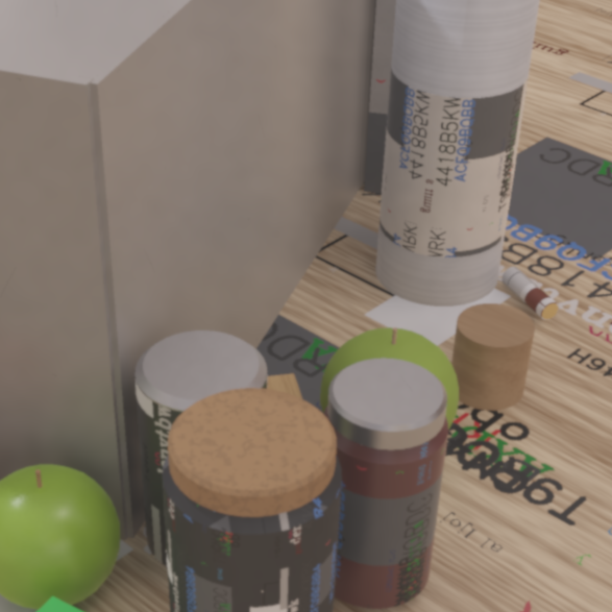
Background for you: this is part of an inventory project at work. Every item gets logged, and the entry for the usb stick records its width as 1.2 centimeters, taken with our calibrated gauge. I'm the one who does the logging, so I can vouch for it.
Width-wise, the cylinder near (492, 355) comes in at 4.6 centimeters.
